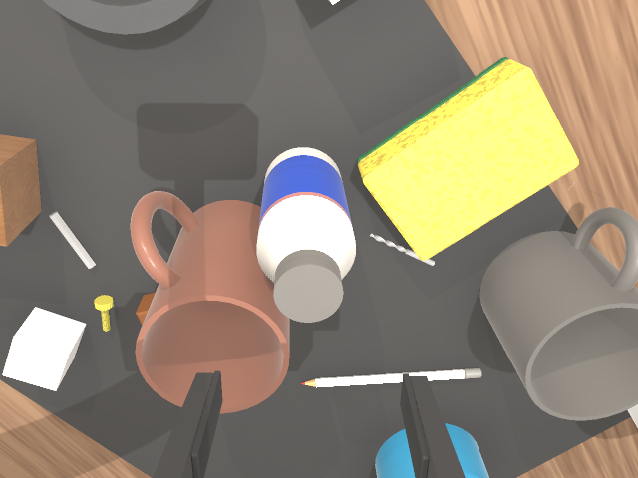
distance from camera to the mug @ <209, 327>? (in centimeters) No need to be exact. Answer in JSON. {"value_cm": 34}
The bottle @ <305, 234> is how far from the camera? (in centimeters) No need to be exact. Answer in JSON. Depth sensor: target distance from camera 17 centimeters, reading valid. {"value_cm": 17}
